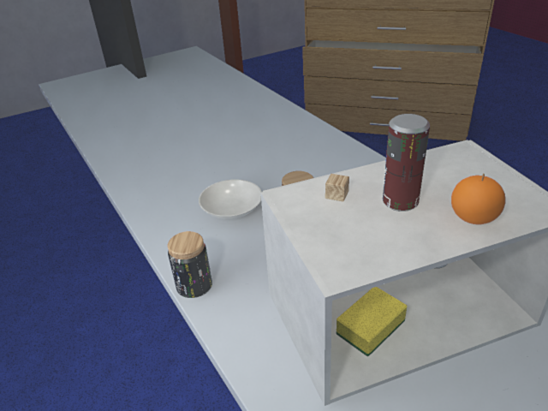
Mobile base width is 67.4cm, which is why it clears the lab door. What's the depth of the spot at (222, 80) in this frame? 178cm
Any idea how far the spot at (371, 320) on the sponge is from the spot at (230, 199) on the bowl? 49.6cm
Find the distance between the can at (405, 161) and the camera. 66.4cm
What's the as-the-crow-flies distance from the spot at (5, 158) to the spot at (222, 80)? 153.9cm
